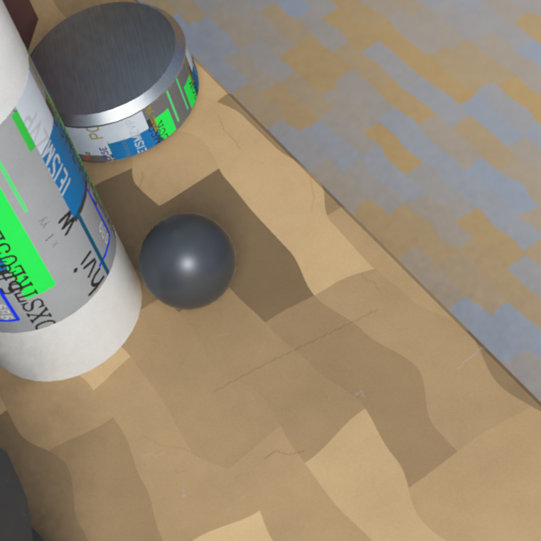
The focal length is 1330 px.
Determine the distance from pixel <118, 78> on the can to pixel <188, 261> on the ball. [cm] 12.5
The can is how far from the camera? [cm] 64.7
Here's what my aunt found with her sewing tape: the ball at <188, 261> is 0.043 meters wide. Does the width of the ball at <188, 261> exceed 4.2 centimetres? yes
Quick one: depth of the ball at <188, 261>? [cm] 58.6
